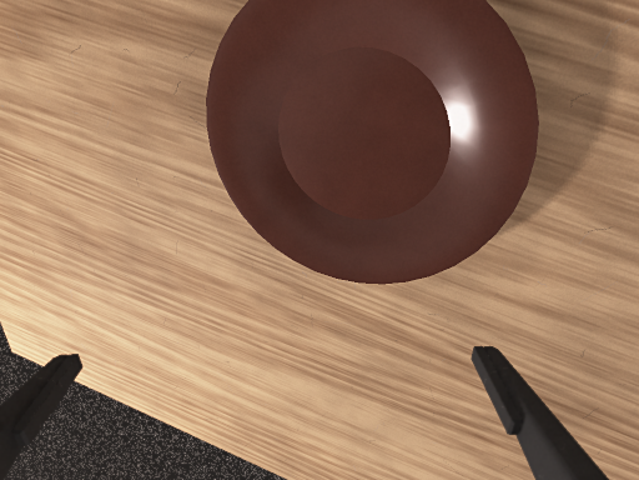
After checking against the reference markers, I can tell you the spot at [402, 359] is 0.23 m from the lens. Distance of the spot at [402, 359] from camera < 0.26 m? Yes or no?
Yes
